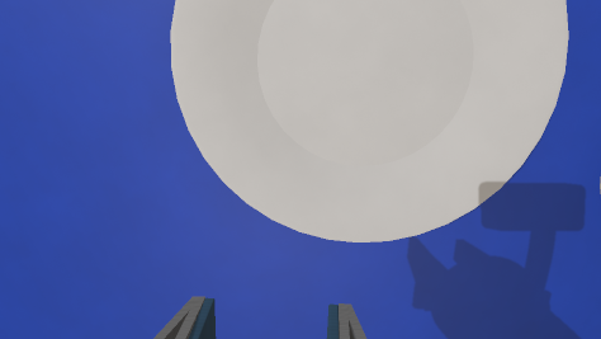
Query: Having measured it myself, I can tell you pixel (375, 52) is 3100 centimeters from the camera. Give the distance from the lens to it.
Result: 3100 centimeters can't be right. It looks like about 32.9 centimeters.
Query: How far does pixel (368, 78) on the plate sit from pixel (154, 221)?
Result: 20.1 centimeters
